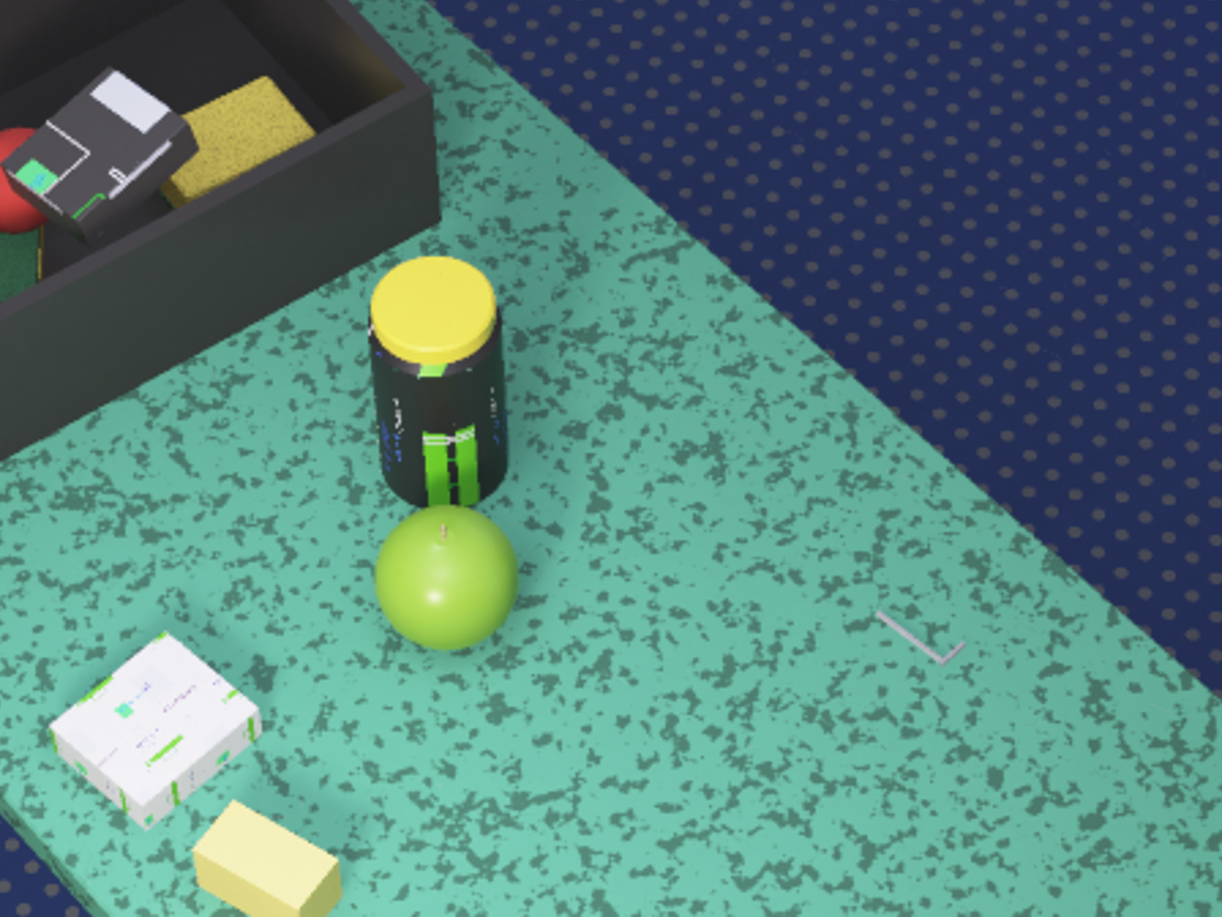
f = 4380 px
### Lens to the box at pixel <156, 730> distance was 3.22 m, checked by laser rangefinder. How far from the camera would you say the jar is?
Around 3.25 m

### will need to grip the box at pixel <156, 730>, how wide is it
Around 0.12 m

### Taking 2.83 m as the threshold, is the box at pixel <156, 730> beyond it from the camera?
Yes

